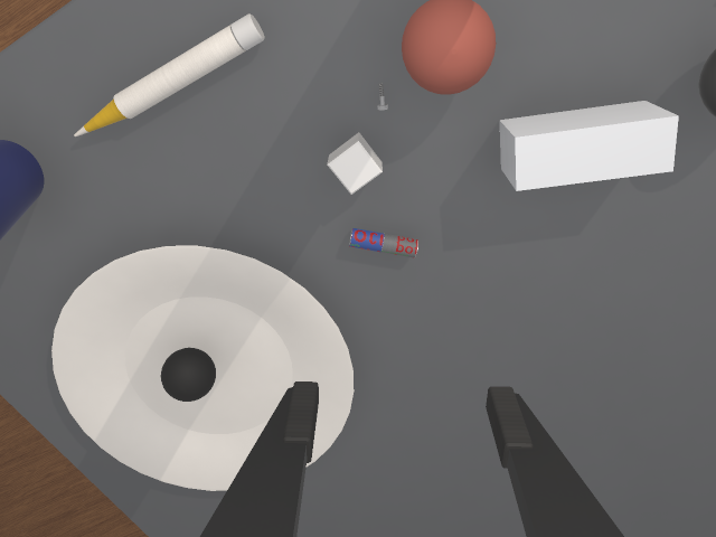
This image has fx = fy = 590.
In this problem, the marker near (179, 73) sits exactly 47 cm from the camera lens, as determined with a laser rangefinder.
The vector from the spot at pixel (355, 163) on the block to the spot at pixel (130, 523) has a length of 200 cm.
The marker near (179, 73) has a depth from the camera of 47 cm.
